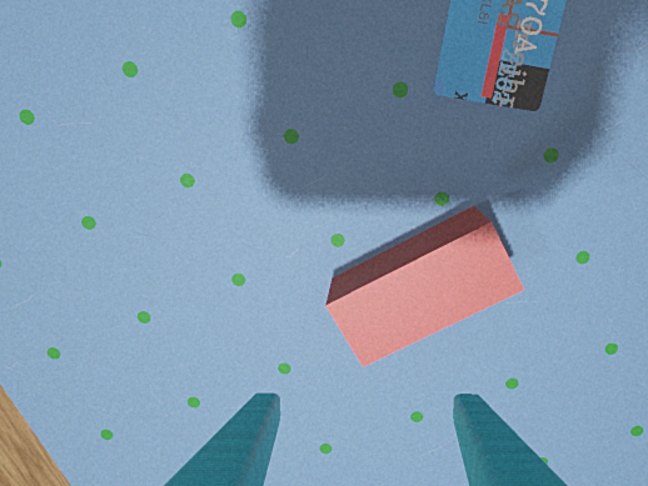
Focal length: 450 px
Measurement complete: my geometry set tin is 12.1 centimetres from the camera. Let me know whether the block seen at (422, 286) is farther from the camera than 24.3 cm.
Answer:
no
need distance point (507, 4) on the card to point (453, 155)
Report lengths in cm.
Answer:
Roughly 7.5 cm.
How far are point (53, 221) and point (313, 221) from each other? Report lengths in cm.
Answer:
Straight line: 13.9 cm.
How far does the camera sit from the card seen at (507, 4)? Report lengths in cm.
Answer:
Looks like 19.8 cm.
